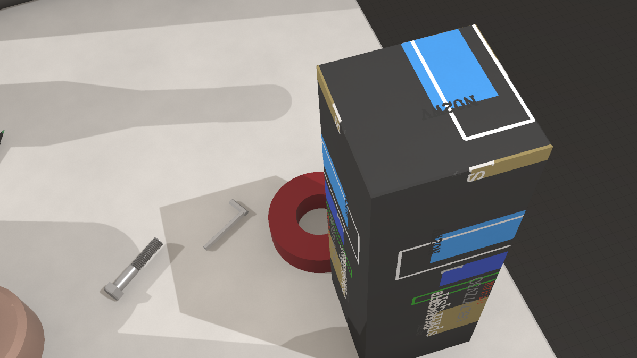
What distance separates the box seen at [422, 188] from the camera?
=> 9.2 in.
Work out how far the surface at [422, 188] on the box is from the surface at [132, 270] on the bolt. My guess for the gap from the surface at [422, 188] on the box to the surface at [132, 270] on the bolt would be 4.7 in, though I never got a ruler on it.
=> 10.4 in.
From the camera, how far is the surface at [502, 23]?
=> 58.1 in.
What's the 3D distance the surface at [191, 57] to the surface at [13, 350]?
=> 10.9 in.
